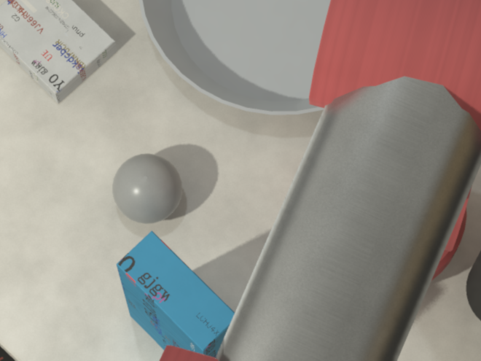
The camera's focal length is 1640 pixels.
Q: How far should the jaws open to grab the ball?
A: Around 55 mm.
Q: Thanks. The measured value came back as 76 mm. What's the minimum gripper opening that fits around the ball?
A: 76 mm.
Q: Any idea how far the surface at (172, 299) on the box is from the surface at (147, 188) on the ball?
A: Around 221 mm.
